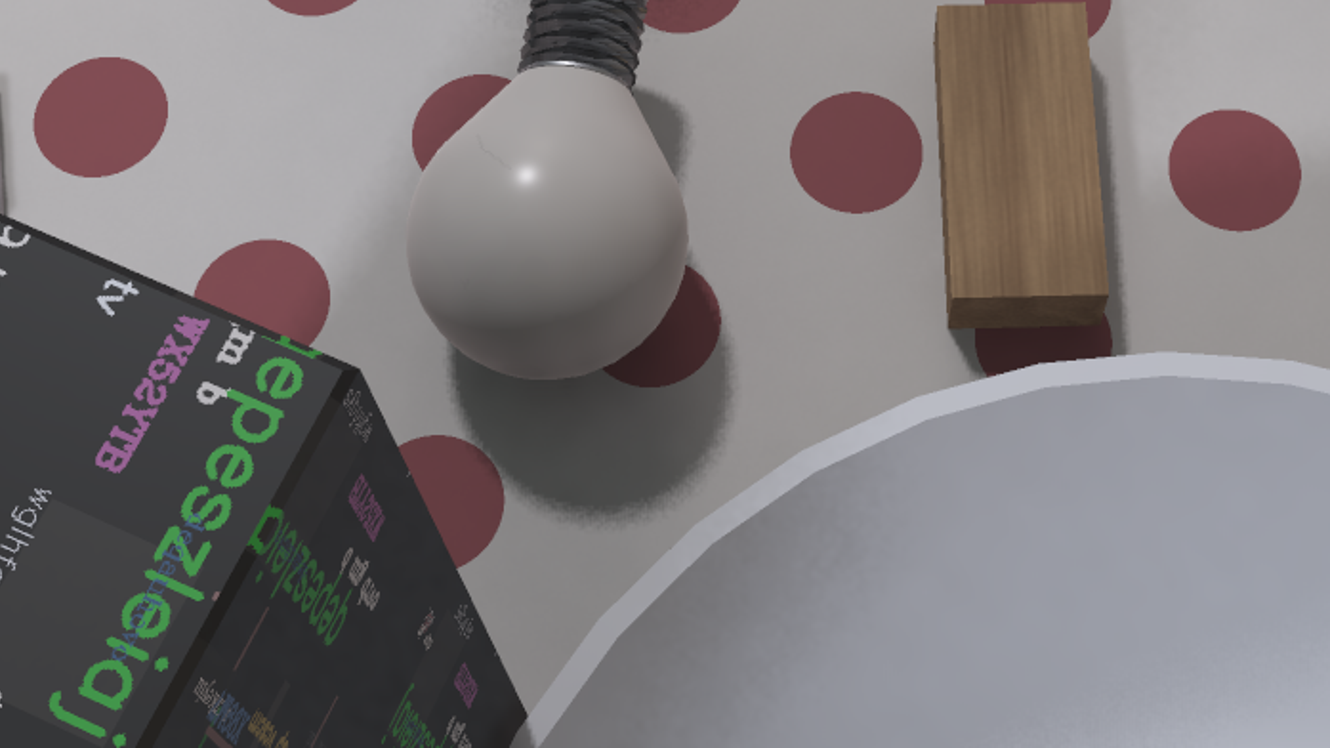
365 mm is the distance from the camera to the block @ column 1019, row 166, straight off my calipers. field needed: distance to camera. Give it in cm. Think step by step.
Distance = 36.5 cm (as stated)
No estimate is needed, so the answer is 36.5 cm.
